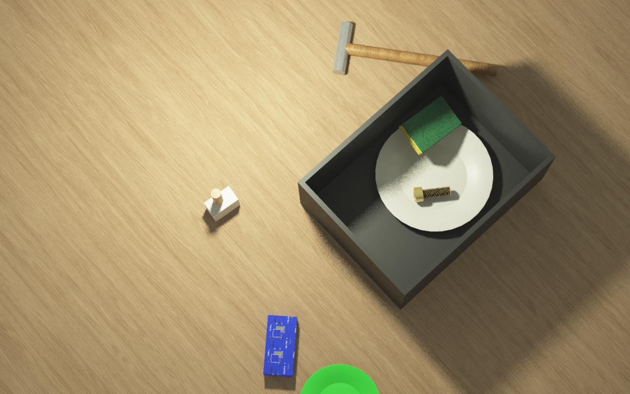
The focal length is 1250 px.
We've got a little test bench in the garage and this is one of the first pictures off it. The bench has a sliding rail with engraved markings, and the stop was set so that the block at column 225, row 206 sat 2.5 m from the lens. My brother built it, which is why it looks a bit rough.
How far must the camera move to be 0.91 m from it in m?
1.59
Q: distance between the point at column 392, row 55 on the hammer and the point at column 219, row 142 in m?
0.4
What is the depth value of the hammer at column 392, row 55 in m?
2.59
